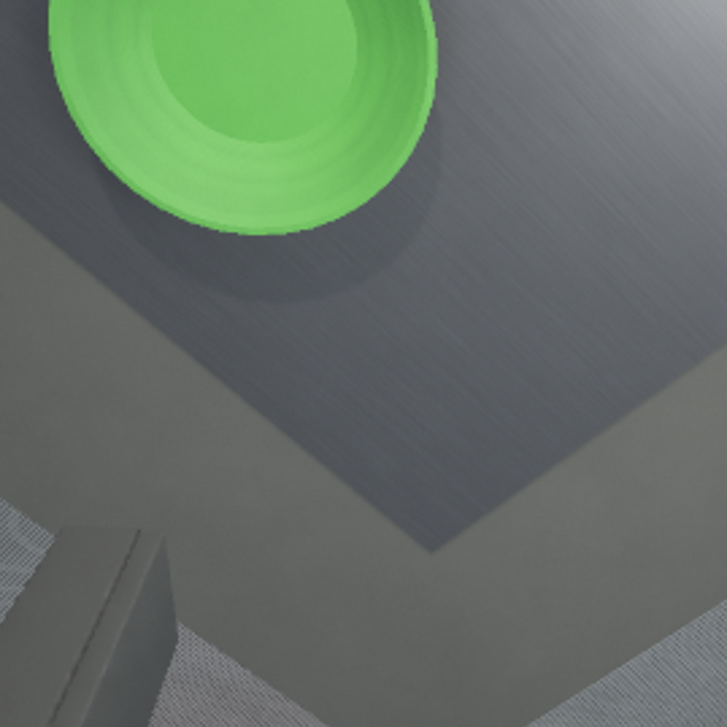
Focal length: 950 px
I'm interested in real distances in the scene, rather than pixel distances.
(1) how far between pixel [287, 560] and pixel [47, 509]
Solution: Roughly 0.125 m.
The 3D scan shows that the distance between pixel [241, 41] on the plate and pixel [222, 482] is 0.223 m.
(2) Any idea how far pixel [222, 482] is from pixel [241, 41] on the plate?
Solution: The stated value is 0.223 m.
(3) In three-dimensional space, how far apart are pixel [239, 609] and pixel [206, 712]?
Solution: Straight line: 1.413 m.
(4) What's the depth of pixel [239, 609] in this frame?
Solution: Depth: 0.534 m.
